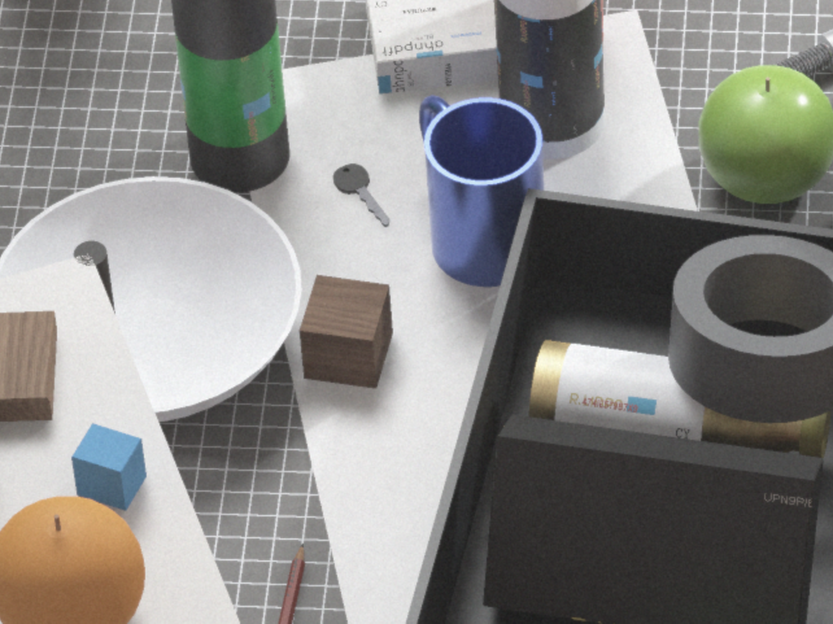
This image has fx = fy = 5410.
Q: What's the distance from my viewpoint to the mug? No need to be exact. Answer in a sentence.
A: The mug sits about 3.1 m away.
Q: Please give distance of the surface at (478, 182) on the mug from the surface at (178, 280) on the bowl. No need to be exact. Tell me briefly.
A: Roughly 0.2 m.
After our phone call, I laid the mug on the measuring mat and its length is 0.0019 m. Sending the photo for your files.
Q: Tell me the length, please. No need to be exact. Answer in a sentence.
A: It looks closer to 0.1 m, so I'd double-check that 0.0019 m.
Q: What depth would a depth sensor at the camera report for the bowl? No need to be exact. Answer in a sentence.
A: That's 3.2 m.
